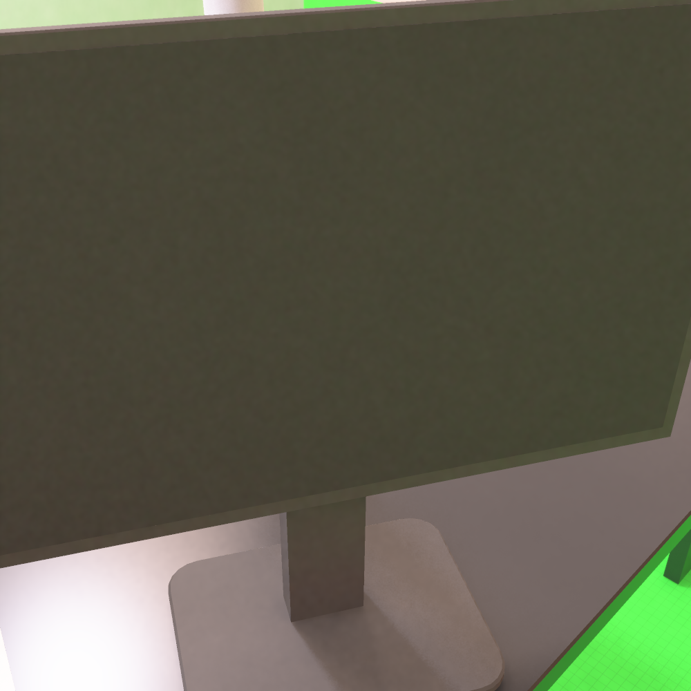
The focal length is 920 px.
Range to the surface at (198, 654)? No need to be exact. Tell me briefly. The surface at (198, 654) is at a depth of 65 centimetres.
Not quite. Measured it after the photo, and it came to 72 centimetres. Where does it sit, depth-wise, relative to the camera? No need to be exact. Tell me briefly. Relative to the camera, the surface at (198, 654) sits at a depth of 72 centimetres.
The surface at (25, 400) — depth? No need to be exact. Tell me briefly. In camera coordinates, the surface at (25, 400) has a depth of 55 centimetres.
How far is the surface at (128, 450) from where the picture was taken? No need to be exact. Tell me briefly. Seen from the camera, the surface at (128, 450) lies at a depth of 59 centimetres.
